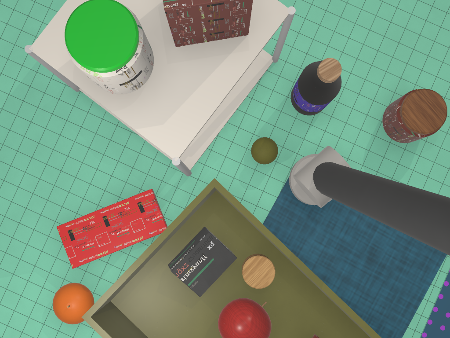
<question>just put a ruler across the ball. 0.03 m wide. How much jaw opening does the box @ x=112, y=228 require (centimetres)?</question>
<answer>Approximately 5 cm</answer>
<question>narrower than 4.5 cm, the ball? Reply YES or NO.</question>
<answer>YES</answer>
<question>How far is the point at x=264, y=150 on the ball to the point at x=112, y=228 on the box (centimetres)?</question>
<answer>Approximately 19.2 cm</answer>
